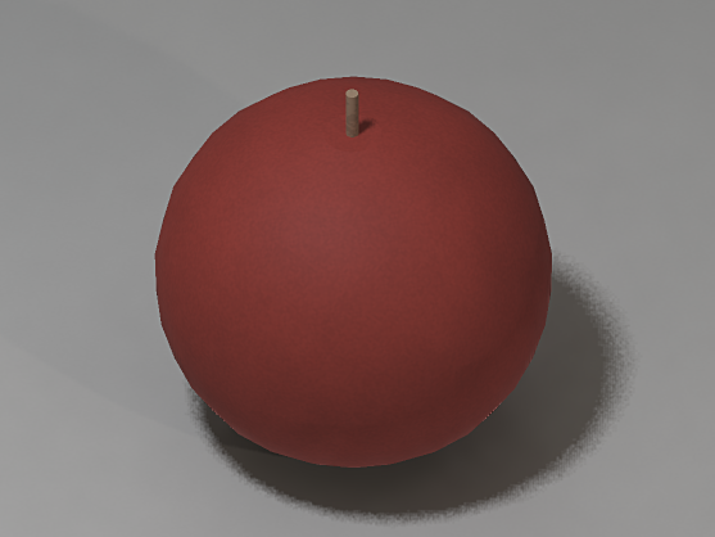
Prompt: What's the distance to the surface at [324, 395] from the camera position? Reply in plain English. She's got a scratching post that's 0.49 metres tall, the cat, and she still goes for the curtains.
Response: About 1.23 metres from the camera.

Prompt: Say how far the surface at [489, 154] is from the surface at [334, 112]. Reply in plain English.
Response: Roughly 0.03 metres in a straight line.

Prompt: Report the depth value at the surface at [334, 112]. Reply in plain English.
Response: Estimated at 1.24 metres.

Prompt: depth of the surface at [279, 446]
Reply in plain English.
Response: Its depth is about 1.25 metres.

